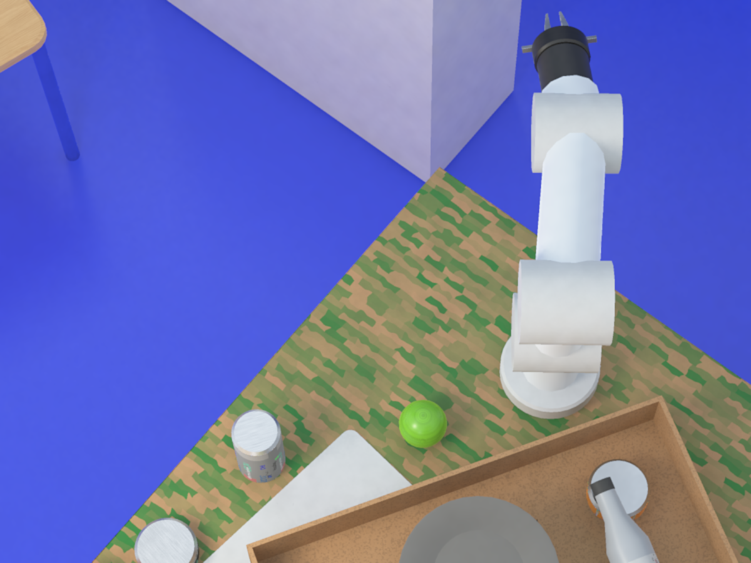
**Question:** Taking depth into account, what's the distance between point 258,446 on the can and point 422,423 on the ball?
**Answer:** Going straight from point 258,446 on the can to point 422,423 on the ball covers 0.8 feet.

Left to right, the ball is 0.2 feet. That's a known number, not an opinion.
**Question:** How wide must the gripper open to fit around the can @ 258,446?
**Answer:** The true width of the can @ 258,446 is 0.2 feet.

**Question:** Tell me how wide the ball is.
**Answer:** The true width of the ball is 0.2 feet.

